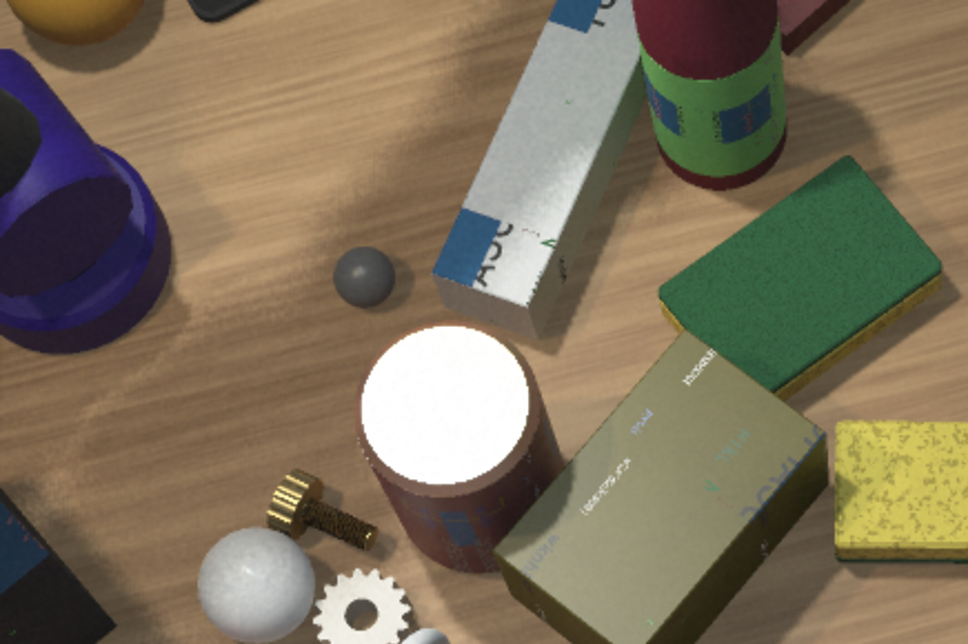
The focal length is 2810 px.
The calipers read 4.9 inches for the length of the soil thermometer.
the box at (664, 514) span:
5.2 inches
